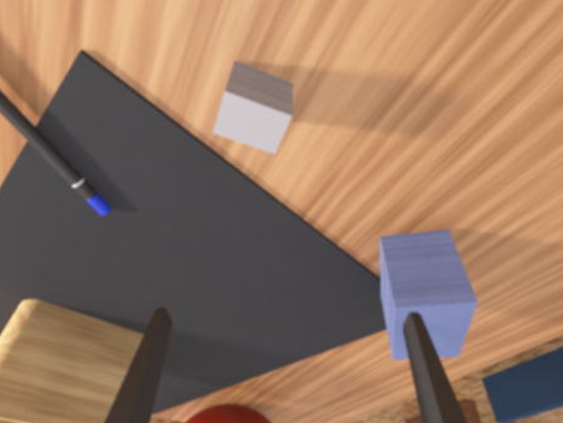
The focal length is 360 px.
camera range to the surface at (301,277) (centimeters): 25.6
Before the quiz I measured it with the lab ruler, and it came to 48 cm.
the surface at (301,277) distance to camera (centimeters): 48
